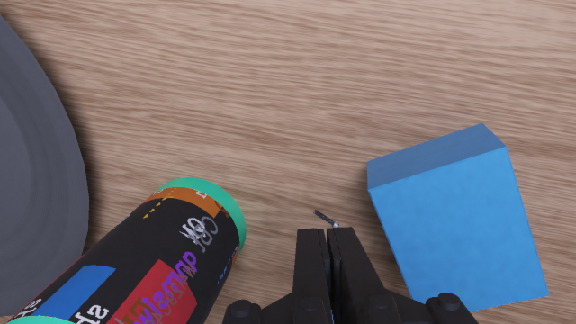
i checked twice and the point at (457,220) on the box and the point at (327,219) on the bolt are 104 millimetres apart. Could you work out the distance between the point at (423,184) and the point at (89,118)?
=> 268 millimetres
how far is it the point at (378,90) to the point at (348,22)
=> 51 millimetres
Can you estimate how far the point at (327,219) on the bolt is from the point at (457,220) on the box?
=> From what you told me, 104 millimetres.
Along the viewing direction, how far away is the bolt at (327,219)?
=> The depth is 320 millimetres.
